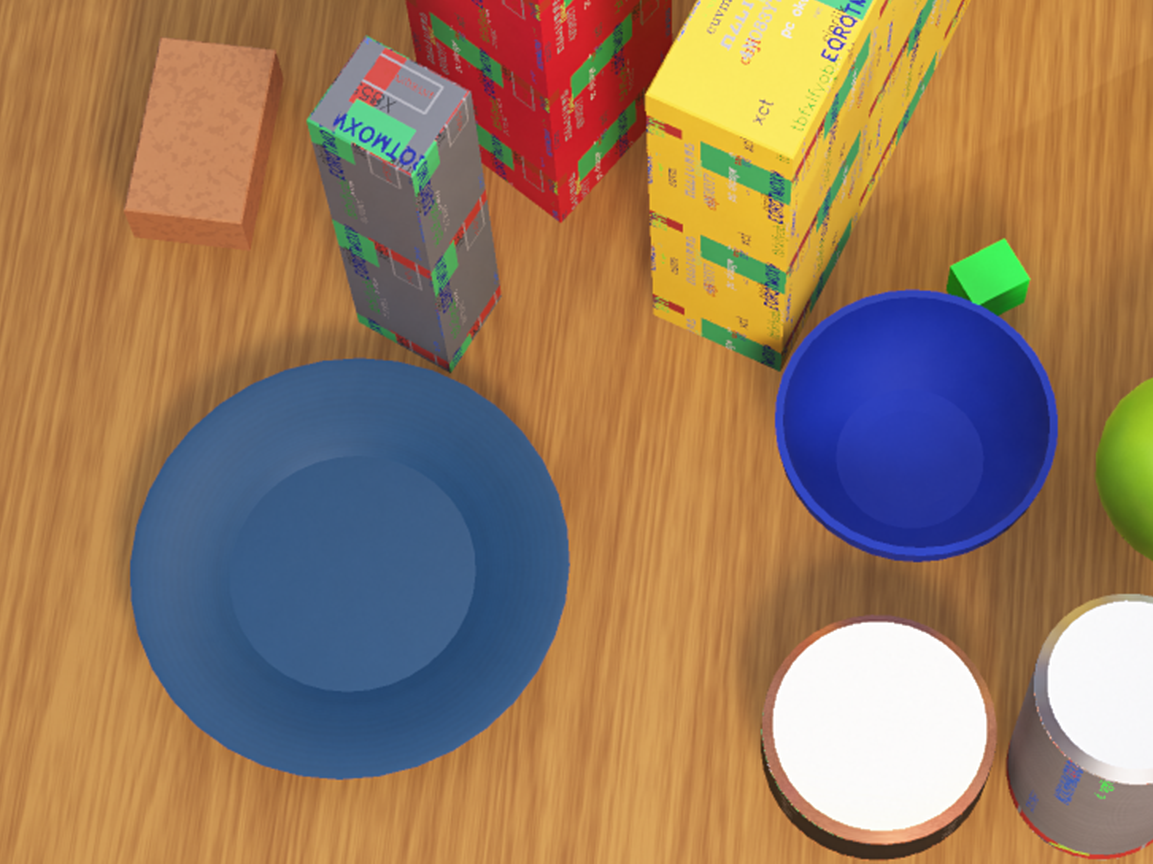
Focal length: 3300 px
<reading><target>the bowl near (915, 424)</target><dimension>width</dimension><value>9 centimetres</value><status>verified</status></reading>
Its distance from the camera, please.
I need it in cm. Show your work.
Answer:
True size = 9.0 cm (your figure)
Edge pixels: (799, 347), (1031, 501)
Size in pixels = √((1031 - 799)² + (501 - 347)²) = 278 px
Depth = focal length · true size / size in pixels = 3300 · 9.0 / 278 = 106.8 cm
